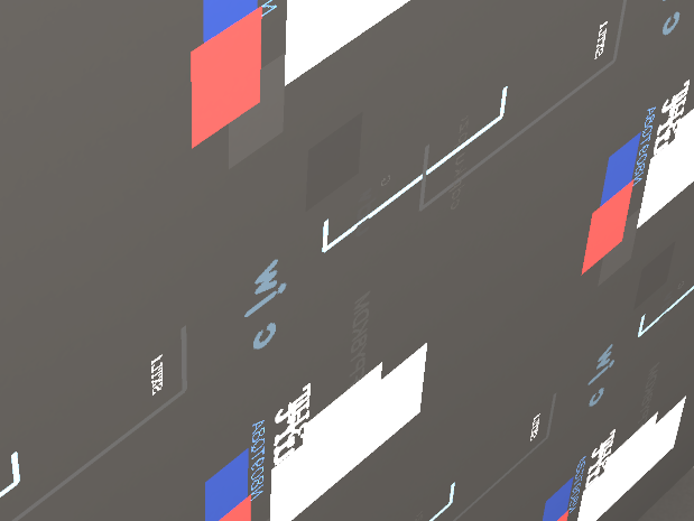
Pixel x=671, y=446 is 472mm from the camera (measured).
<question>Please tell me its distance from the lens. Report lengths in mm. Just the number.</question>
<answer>472</answer>
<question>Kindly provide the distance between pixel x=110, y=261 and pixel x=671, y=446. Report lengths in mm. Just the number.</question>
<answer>240</answer>
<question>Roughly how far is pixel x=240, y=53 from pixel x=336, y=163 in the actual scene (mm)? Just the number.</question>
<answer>36</answer>
